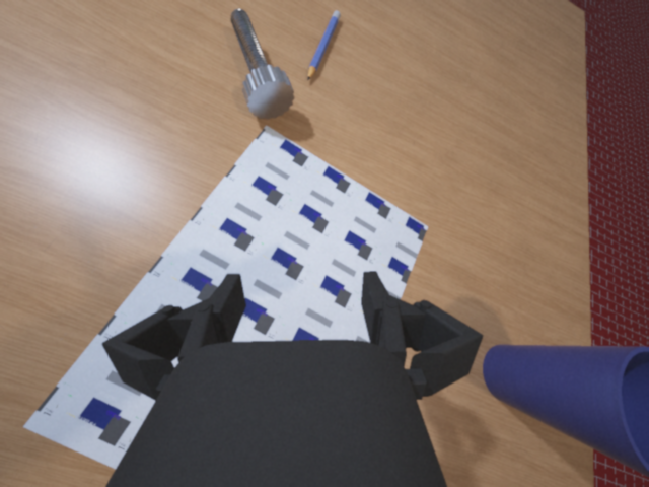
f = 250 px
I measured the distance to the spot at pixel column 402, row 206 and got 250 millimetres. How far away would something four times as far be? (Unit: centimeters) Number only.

100

